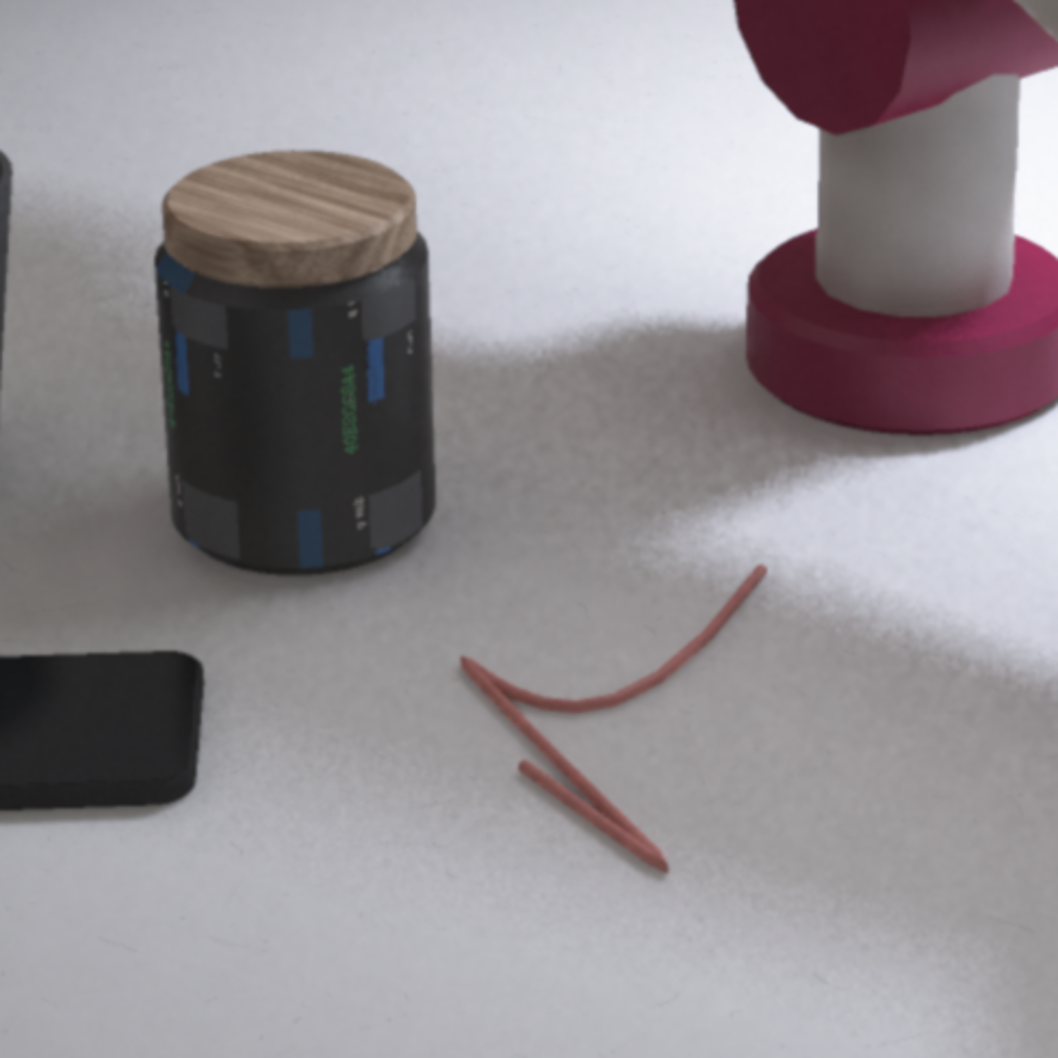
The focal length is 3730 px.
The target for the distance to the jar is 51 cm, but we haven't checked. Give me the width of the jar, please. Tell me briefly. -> Just about 8.3 cm.
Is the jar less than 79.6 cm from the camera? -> No
